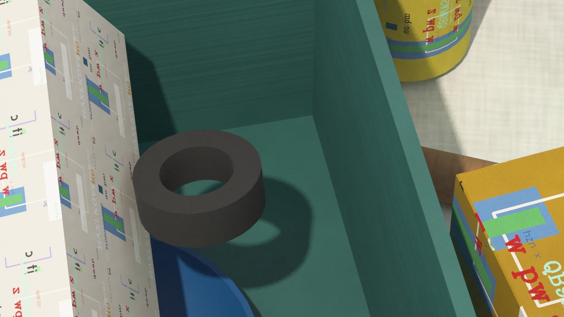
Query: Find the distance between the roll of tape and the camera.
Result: 0.88 m.
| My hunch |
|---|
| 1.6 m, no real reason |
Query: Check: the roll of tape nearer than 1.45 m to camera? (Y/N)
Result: Y.
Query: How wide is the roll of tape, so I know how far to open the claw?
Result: 0.05 m.
